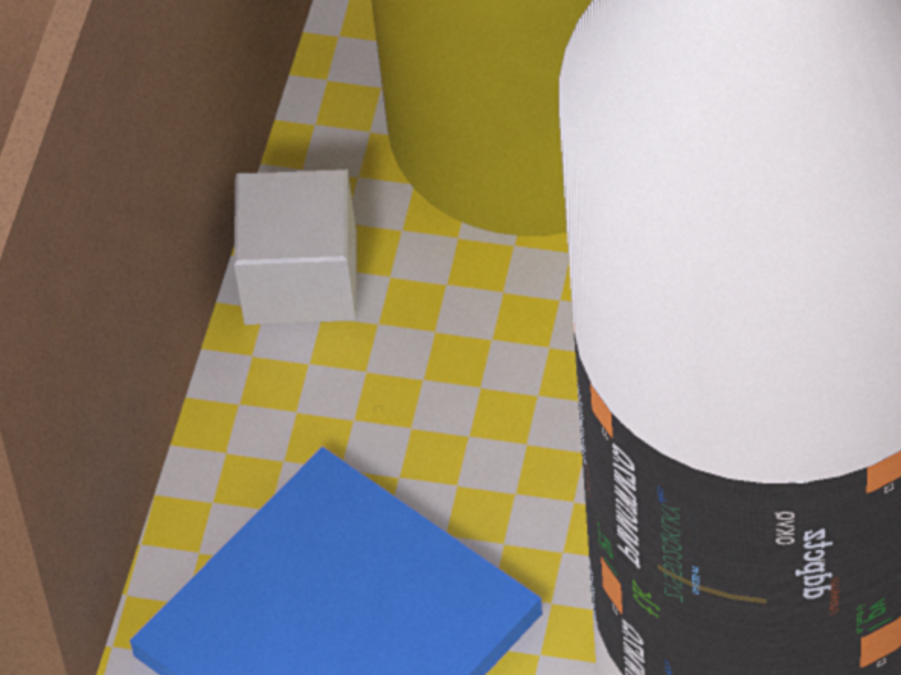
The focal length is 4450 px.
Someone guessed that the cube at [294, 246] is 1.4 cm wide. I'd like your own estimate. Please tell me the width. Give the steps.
Depth ≈ 111.6 cm
Endpoints: (236, 249), (355, 244)
Apparent size = √((355 - 236)² + (249 - 244)²) = 119 px
Physical size = depth × apparent size / focal length = 111.6 × 119 / 4450 = 3.0 cm
